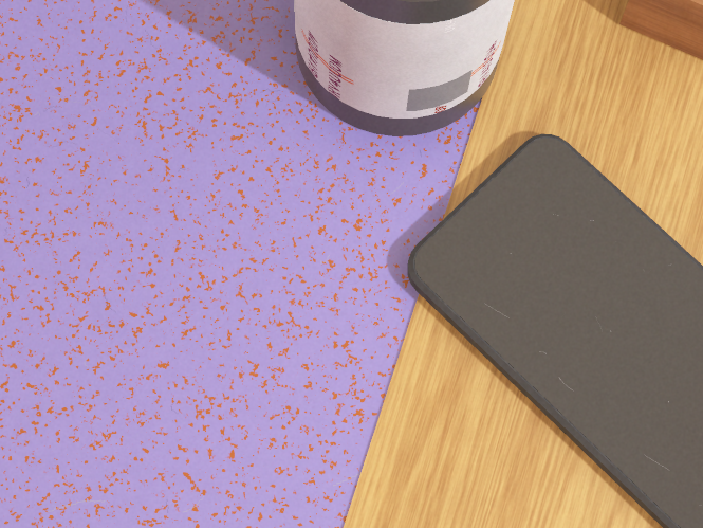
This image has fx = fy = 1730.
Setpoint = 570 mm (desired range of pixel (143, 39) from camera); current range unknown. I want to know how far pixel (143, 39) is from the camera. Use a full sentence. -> Pixel (143, 39) has a depth from the camera of 566 mm.
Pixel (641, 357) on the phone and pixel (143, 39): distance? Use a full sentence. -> The Euclidean distance from pixel (641, 357) on the phone to pixel (143, 39) measures 190 mm.
